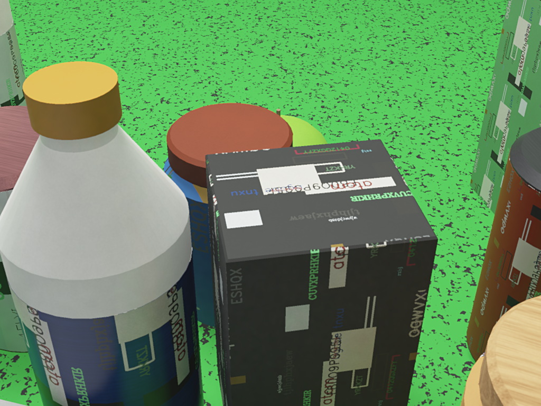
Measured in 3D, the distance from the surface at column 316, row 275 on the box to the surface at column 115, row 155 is 3 in.
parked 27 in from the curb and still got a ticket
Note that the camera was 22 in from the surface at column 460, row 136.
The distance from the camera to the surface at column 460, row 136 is 22 in.
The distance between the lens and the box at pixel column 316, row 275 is 10 in.
